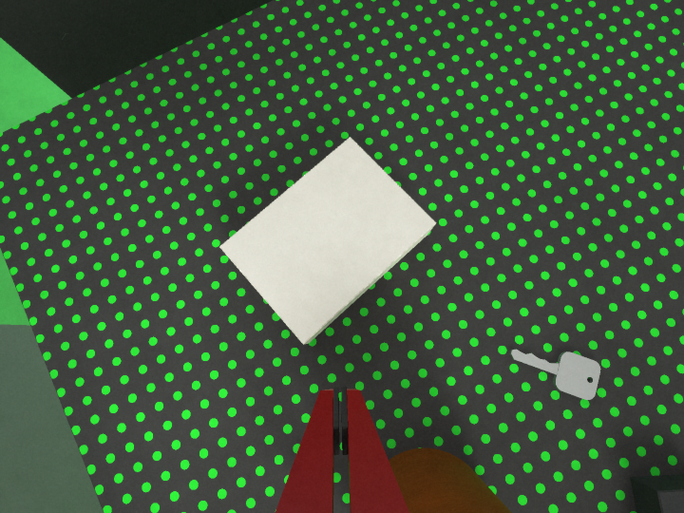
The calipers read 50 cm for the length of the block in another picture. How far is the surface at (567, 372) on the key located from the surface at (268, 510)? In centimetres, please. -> Approximately 23 cm.
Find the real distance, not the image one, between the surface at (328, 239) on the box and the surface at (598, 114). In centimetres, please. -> About 25 cm, straight-line.
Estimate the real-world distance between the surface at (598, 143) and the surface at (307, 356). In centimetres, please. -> About 28 cm.
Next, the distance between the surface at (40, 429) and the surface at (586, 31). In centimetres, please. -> That's roughly 86 cm.
